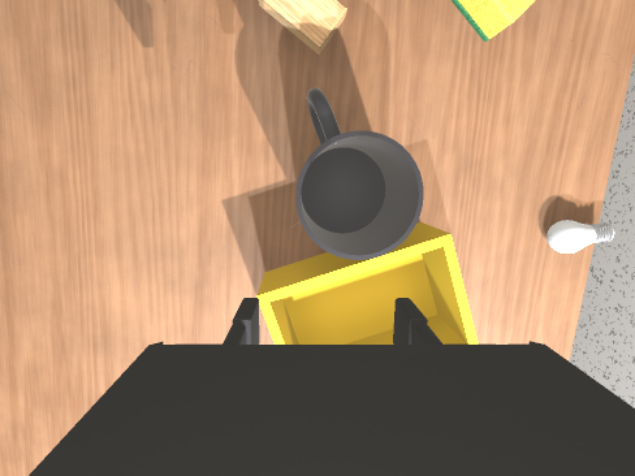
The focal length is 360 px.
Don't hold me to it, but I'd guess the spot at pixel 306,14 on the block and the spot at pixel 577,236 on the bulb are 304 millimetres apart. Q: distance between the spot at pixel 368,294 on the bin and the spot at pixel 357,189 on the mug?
Roughly 95 millimetres in a straight line.
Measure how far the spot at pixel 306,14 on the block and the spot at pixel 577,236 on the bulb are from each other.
They're about 276 millimetres apart.
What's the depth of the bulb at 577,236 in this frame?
292 millimetres from the camera.
